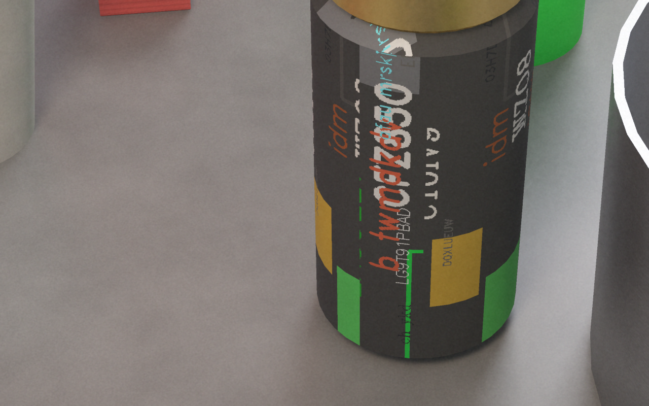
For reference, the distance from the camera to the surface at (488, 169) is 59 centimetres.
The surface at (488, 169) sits 59 centimetres from the camera.
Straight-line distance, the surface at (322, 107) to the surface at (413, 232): 5 centimetres.
